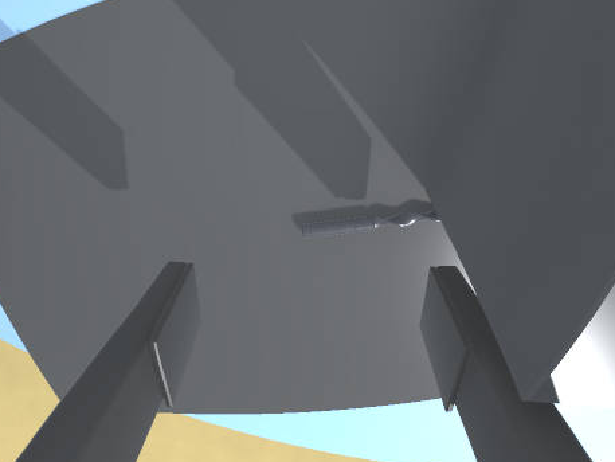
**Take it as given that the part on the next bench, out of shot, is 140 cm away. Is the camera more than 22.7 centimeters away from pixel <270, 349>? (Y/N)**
N

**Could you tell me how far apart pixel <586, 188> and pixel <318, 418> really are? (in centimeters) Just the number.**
18.9

